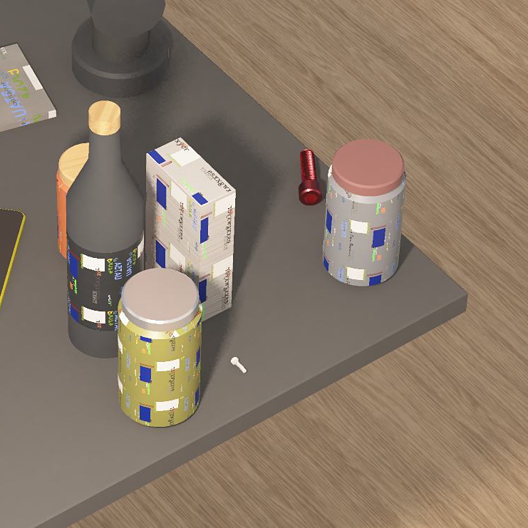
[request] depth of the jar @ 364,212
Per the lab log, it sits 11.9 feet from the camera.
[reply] 11.9 feet
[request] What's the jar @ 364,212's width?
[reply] 0.3 feet
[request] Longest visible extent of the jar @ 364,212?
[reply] 0.6 feet
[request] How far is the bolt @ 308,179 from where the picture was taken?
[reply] 12.6 feet
